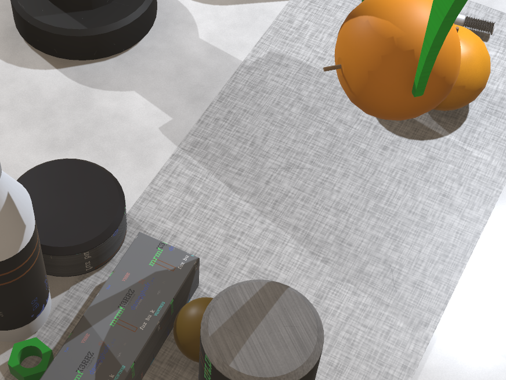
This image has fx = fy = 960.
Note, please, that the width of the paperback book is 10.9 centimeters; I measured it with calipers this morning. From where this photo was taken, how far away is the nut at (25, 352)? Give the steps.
Real size ≈ 2.7 cm
Edges: (12, 347), (44, 372)
Apparent size = √((44 - 12)² + (372 - 347)²) = 41 px
Depth = focal length × real size / apparent size = 960 × 2.7 / 41 = 63.2 cm
